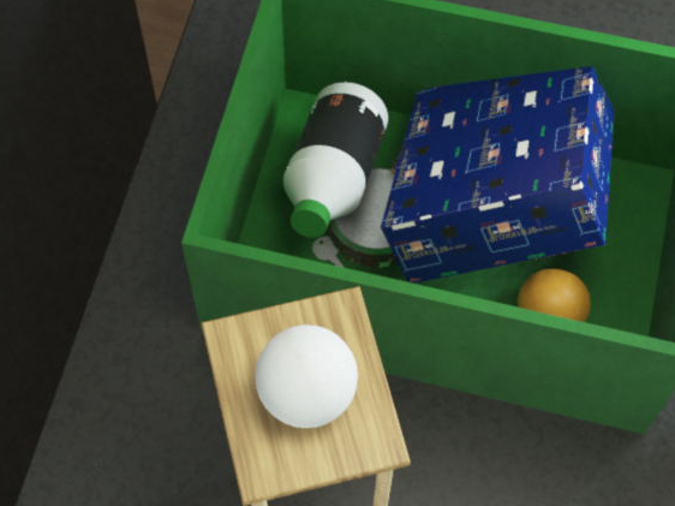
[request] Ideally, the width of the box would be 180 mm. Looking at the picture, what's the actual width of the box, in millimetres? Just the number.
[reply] 177
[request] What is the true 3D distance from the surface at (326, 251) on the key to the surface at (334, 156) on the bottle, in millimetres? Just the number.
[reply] 116
